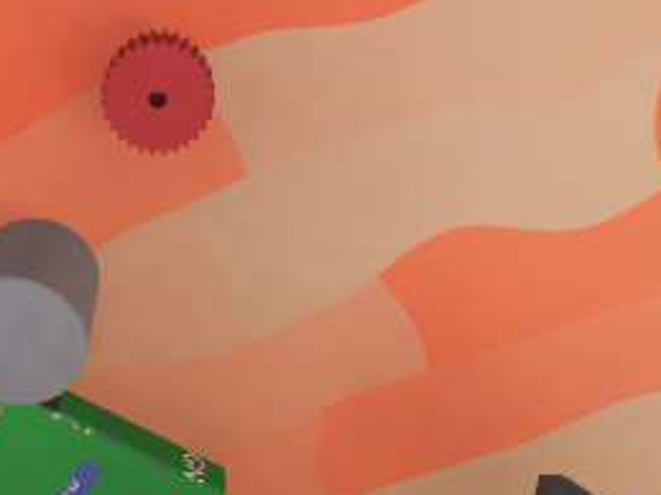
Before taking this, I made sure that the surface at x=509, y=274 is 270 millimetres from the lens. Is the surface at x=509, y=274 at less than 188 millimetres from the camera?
No.
